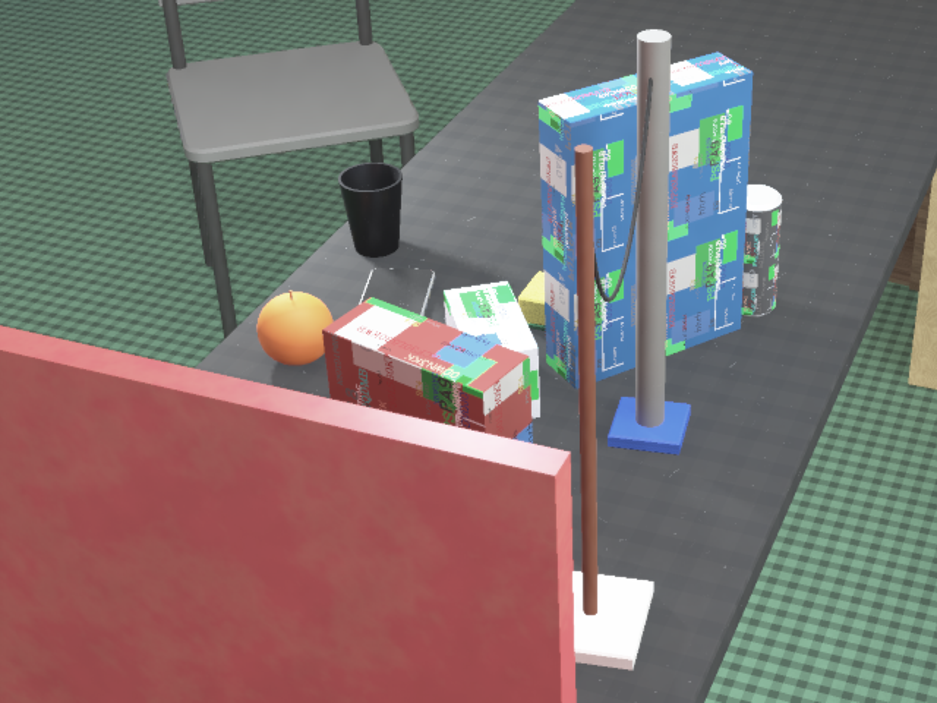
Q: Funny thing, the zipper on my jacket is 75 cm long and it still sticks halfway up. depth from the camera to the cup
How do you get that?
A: Real size: about 10.6 cm
Edge pixels: (370, 163), (370, 257)
Size in pixels = 257 - 163 = 94 px
Focal length: about 1610 px
Distance = focal length * real size / size in pixels = 1610 * 10.6 / 94 = 181.6 cm
